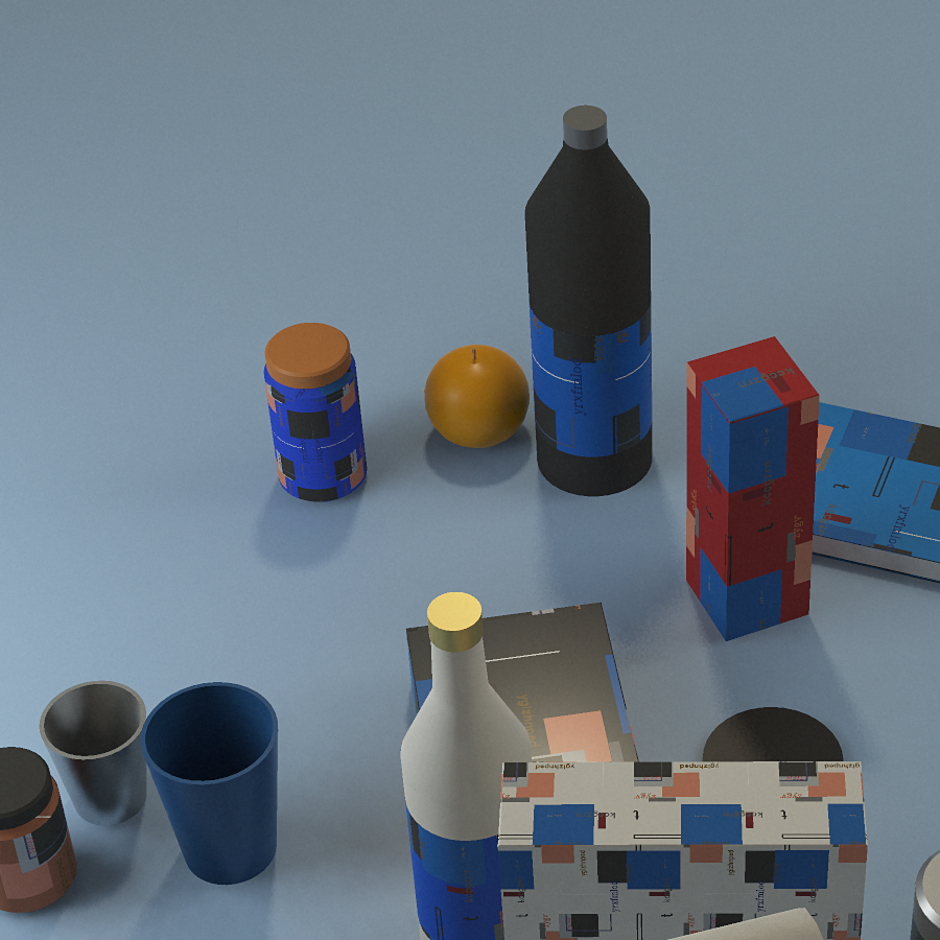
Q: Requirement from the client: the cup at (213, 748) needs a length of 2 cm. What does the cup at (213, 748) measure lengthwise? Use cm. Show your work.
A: Distance from the camera ≈ 164.9 cm
Edge pixels: (208, 683), (208, 882)
Apparent span = 882 − 683 = 199 px
Focal length ≈ 2580 px
Real span = distance from the camera × apparent span / focal length = 164.9 × 199 / 2580 = 12.7 cm
